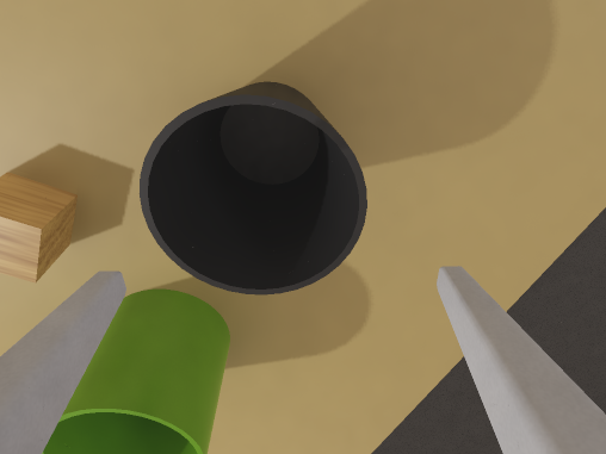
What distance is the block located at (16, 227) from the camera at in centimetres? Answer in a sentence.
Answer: In camera coordinates, the block located at (16, 227) has a depth of 20.5 cm.
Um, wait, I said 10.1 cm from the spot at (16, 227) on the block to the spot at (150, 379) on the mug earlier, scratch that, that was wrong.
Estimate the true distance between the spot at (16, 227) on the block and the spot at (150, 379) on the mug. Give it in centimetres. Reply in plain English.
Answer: Straight-line distance, the spot at (16, 227) on the block to the spot at (150, 379) on the mug: 10.3 cm.
